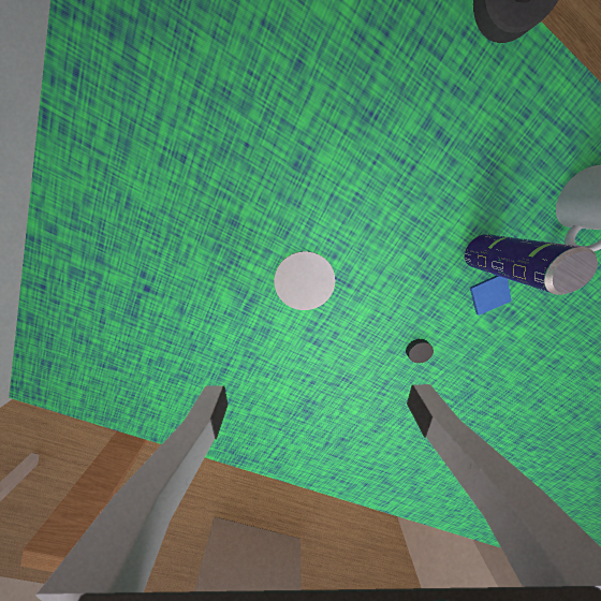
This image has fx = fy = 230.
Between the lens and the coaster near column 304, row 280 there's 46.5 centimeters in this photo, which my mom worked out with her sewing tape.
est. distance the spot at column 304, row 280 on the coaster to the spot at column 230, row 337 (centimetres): 21.4
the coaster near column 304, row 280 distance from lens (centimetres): 46.5
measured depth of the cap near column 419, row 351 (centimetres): 52.4
